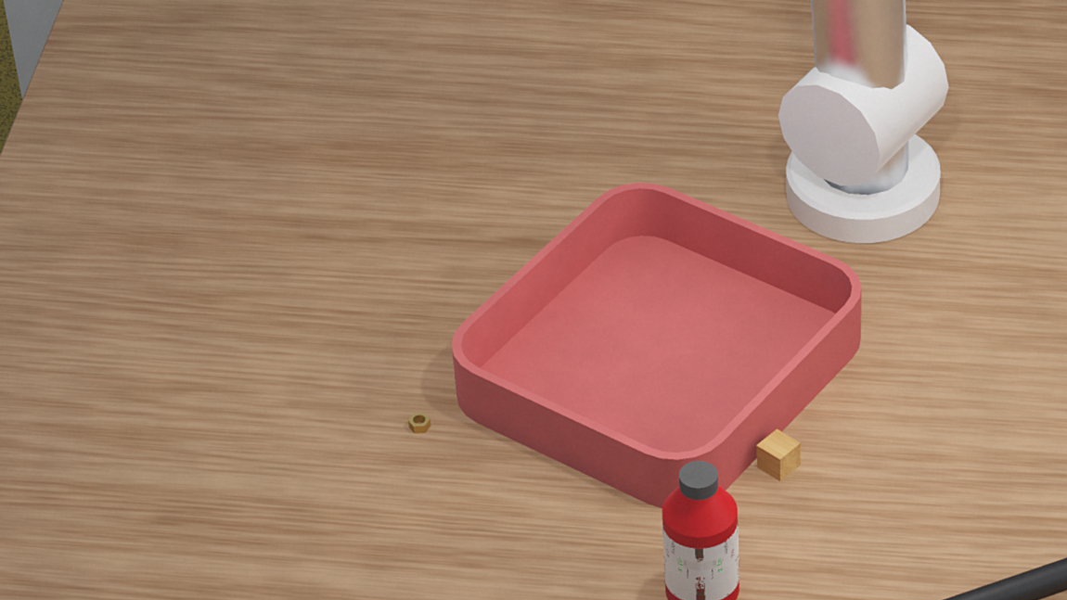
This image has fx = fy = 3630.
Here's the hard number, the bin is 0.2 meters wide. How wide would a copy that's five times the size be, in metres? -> 1 meter
